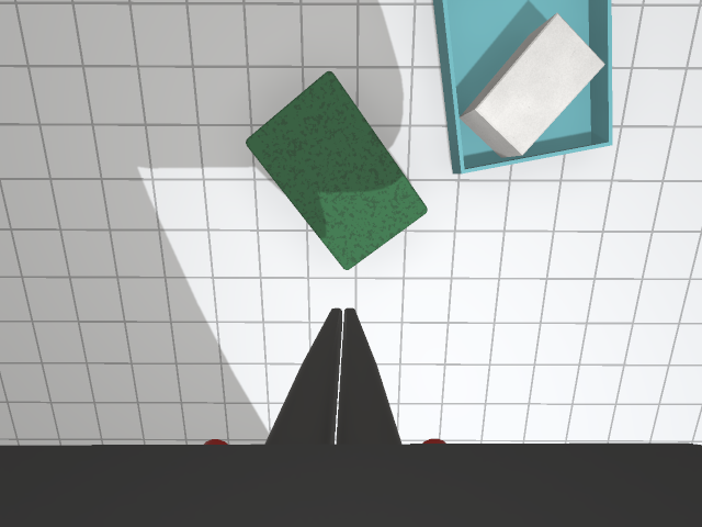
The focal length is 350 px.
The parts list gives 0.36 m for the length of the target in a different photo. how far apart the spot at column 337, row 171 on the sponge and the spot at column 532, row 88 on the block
0.113 m
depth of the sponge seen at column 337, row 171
0.201 m
